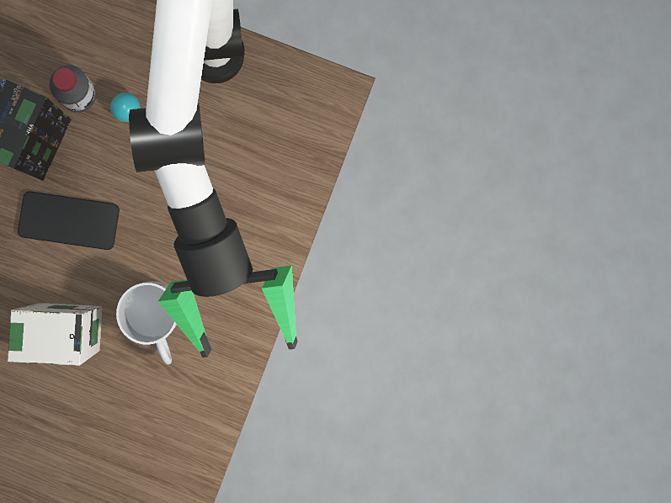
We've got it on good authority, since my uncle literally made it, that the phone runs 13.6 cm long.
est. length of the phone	13.6 cm.
